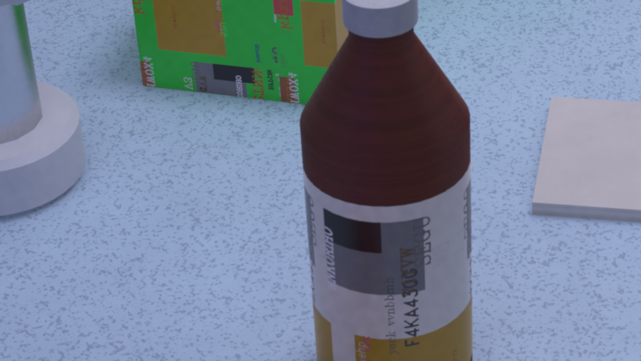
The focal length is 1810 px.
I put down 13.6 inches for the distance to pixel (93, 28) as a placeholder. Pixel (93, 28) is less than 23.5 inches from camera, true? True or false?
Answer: False
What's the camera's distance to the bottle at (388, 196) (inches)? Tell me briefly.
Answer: The z-distance from the camera to the bottle at (388, 196) is 28.4 inches.
